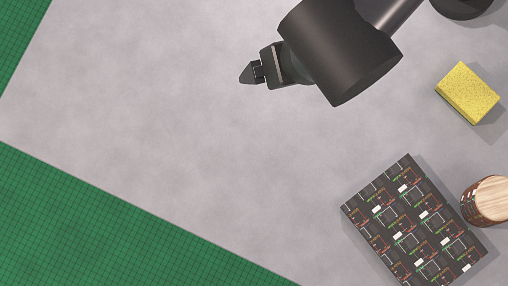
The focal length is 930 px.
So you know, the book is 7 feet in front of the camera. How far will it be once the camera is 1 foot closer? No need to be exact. 6 feet.
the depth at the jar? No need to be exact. Around 7 feet.
